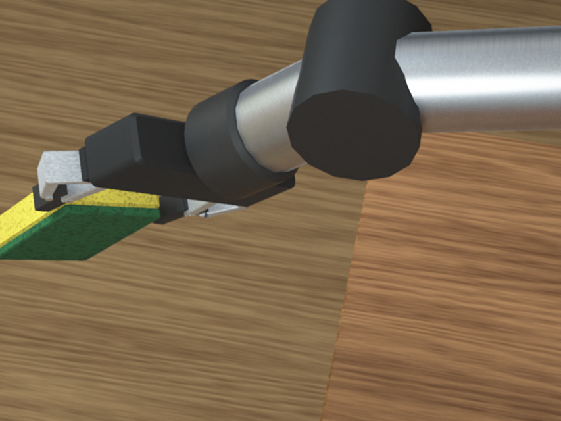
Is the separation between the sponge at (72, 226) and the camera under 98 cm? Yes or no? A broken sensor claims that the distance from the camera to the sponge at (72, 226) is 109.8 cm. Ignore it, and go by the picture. Yes.
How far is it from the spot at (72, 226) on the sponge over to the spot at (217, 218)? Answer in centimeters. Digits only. 118.7
